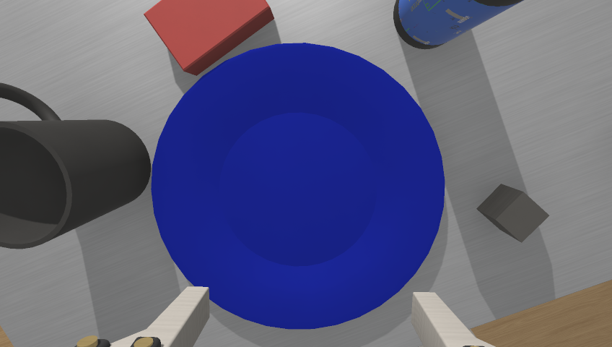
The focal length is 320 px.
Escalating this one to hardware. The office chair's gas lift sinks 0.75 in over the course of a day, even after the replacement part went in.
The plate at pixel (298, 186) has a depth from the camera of 10.2 in.
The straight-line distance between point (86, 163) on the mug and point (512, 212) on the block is 11.5 in.
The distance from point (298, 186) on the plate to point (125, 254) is 6.5 in.
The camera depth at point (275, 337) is 11.4 in.
